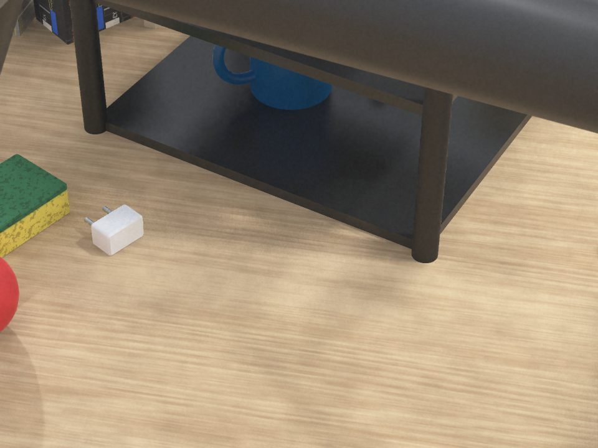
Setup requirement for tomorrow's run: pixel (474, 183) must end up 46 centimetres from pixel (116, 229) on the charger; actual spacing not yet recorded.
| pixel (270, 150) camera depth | 122 centimetres. |
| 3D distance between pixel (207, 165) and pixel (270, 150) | 5 centimetres. |
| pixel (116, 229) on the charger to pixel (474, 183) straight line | 30 centimetres. |
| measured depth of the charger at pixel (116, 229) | 113 centimetres. |
